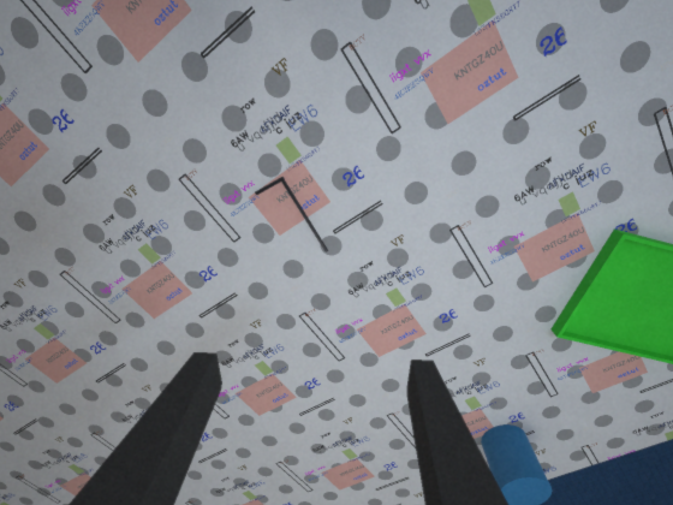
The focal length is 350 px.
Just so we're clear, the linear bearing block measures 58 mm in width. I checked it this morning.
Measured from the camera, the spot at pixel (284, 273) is 308 mm away.
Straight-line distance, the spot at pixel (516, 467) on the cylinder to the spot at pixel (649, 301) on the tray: 192 mm.
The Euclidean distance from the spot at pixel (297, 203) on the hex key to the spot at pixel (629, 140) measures 243 mm.
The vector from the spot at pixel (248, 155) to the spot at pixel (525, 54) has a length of 201 mm.
